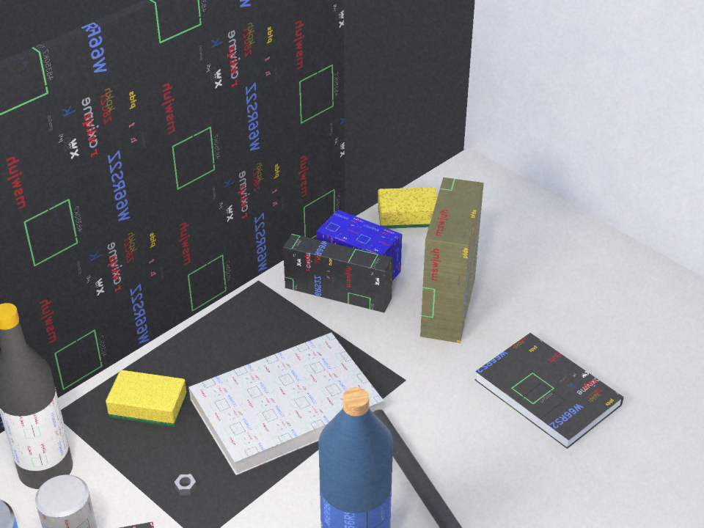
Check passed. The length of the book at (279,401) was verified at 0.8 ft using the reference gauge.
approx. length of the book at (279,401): 0.8 ft
